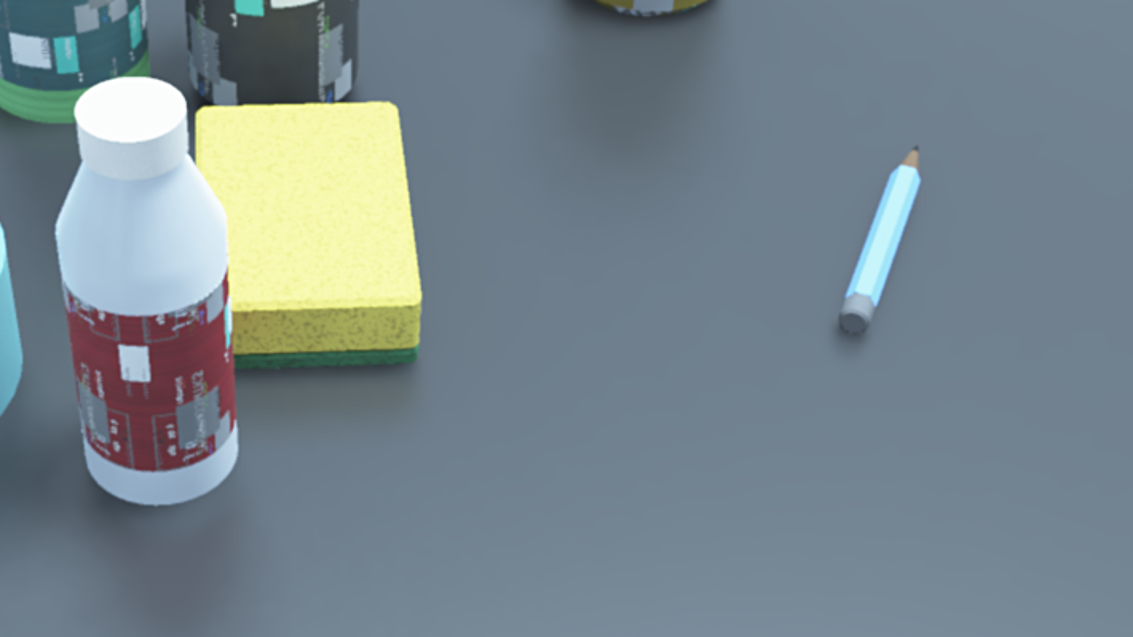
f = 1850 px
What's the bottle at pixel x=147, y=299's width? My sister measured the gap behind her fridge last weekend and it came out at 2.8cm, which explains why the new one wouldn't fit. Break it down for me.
Depth ≈ 53.9 cm
Endpoints: (64, 296), (228, 286)
Size in pixels = √((228 − 64)² + (296 − 286)²) = 164 px
Real size = depth × size in pixels ÷ focal length = 53.9 × 164 ÷ 1850 = 4.8 cm
